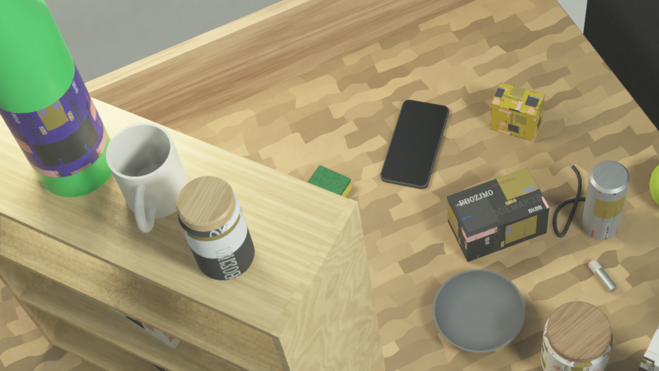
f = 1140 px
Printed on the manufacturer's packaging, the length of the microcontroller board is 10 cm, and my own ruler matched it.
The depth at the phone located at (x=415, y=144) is 173 cm.
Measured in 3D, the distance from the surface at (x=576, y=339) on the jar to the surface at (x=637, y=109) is 46 cm.
